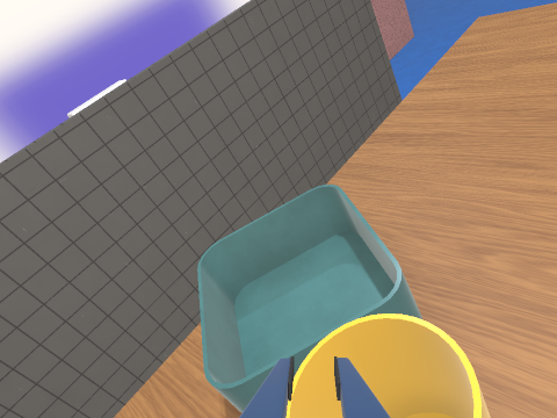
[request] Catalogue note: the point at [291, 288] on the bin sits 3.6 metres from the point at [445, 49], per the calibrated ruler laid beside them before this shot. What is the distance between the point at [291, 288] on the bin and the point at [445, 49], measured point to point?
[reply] 3.6 metres
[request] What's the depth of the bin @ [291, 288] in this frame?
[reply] 0.573 metres
